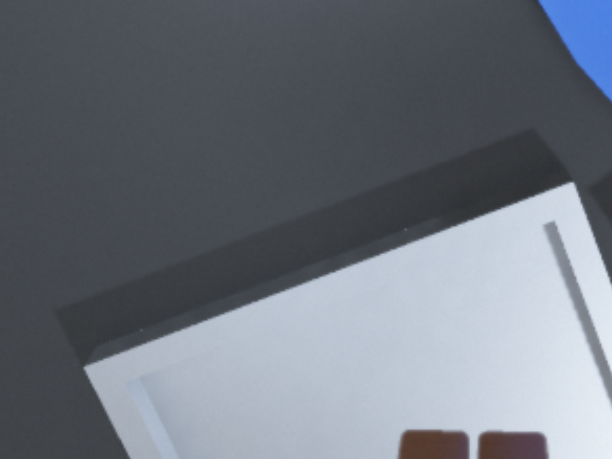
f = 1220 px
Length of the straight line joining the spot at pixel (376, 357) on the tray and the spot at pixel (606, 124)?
7 cm
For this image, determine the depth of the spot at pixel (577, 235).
24.5 cm
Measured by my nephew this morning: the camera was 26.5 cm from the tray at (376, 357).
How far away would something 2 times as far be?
53 cm
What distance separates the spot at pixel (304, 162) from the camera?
25.7 cm
